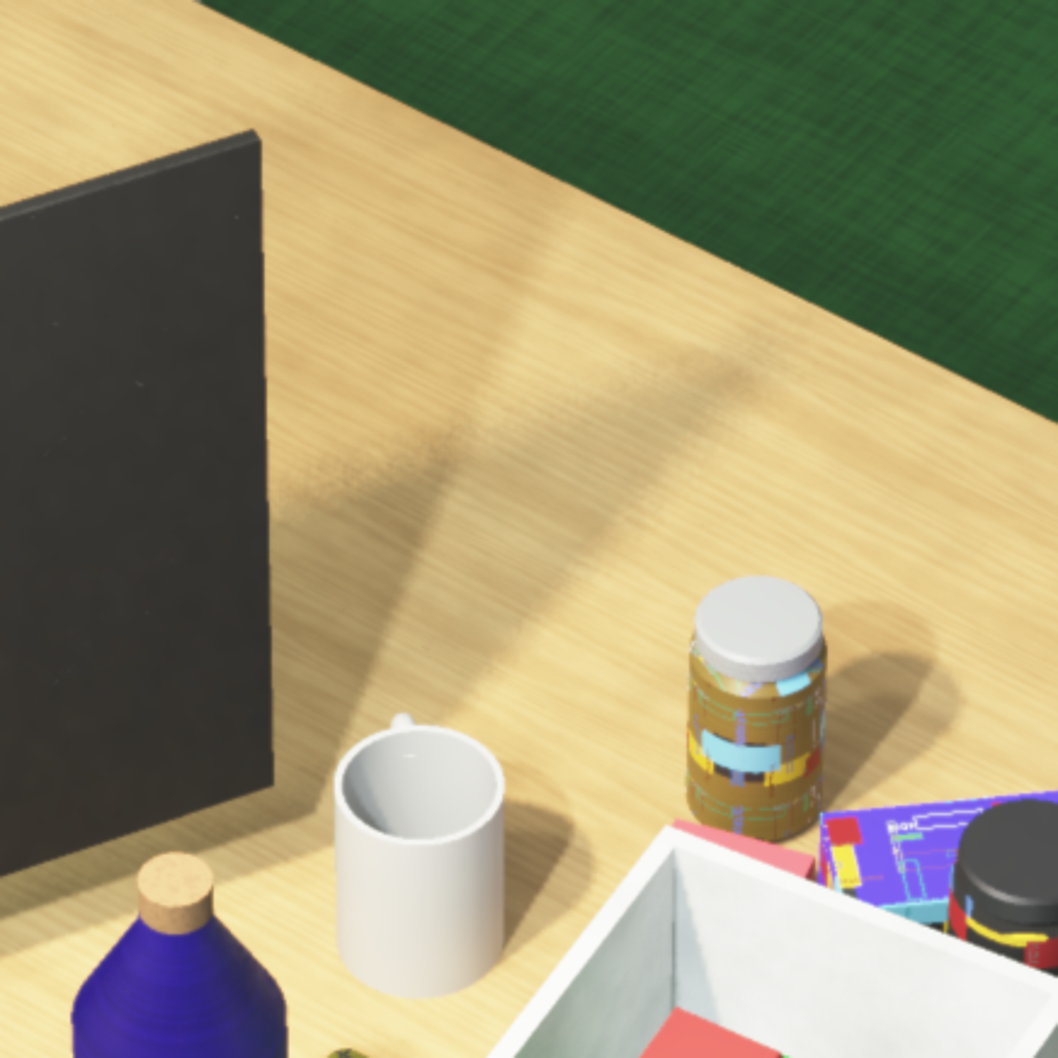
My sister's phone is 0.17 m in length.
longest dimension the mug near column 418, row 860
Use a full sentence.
Along its longest axis, the mug near column 418, row 860 measures 0.12 m.

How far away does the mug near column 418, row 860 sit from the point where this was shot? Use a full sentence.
Along the camera's viewing axis, the mug near column 418, row 860 is 4.15 m out.

